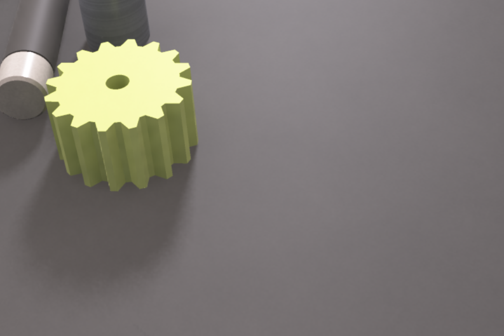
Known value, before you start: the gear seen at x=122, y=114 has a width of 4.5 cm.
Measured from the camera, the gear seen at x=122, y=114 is 23.8 cm away.
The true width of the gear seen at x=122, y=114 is 4.5 cm.
